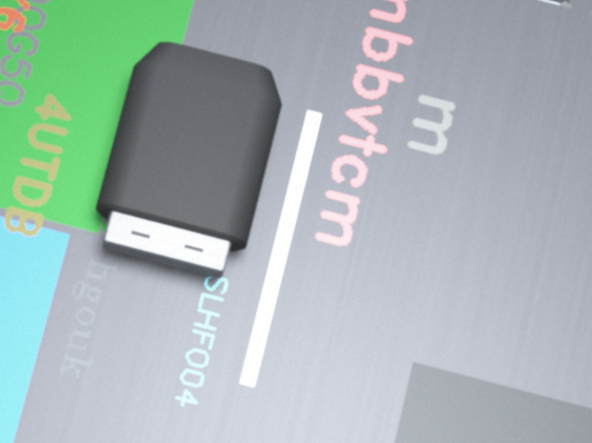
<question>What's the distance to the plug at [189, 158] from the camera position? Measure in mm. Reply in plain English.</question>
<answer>Measured from the camera, the plug at [189, 158] is 554 mm away.</answer>
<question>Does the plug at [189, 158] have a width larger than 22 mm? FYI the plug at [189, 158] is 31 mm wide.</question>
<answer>Yes.</answer>
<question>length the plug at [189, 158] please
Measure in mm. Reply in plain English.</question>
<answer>The span of the plug at [189, 158] along its longest direction is 44 mm.</answer>
